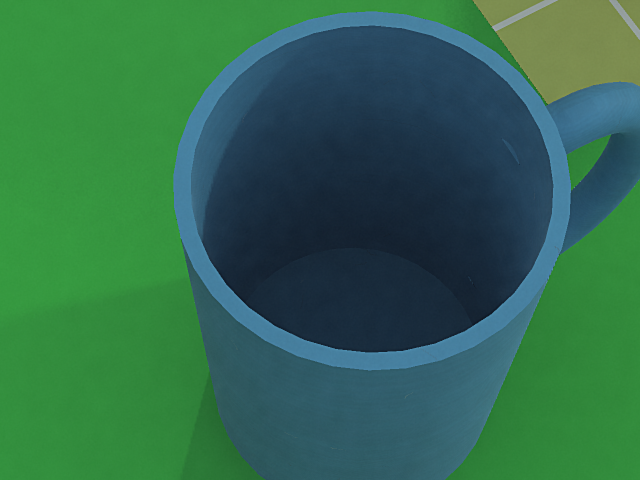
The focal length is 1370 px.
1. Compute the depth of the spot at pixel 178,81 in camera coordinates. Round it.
roughly 36 centimeters
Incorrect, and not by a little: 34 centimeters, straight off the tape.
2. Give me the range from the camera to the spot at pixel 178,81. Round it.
34 centimeters
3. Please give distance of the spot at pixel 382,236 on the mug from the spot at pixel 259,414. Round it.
roughly 7 centimeters
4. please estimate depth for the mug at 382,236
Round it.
roughly 31 centimeters
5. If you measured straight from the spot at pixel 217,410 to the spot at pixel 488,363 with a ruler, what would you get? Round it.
roughly 10 centimeters
